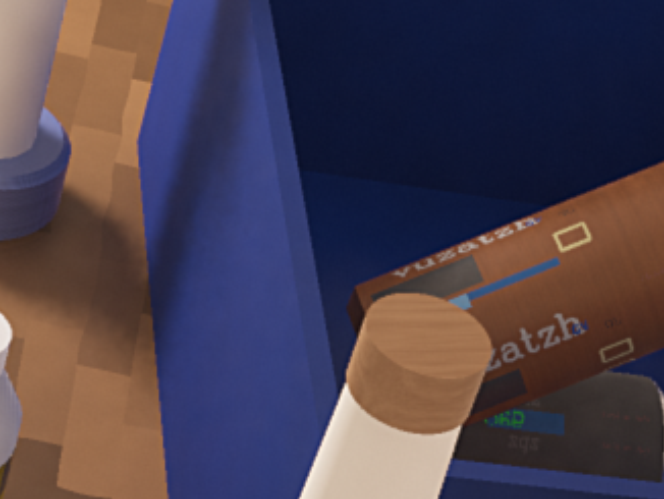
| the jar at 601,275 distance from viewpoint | 846 mm |
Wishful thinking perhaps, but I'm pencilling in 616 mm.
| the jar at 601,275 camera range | 846 mm |
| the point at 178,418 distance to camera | 929 mm |
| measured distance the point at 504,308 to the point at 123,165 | 300 mm |
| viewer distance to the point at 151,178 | 1061 mm |
